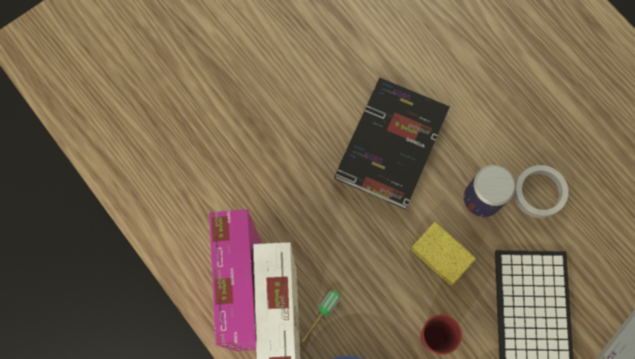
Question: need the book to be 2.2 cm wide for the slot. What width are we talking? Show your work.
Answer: Distance ≈ 145.4 cm
Endpoints: (356, 127), (428, 158)
Size in pixels = √((428 − 356)² + (158 − 127)²) = 78 px
Focal length ≈ 770 px
Real size = distance × size in pixels ÷ focal length = 145.4 × 78 ÷ 770 = 14.7 cm
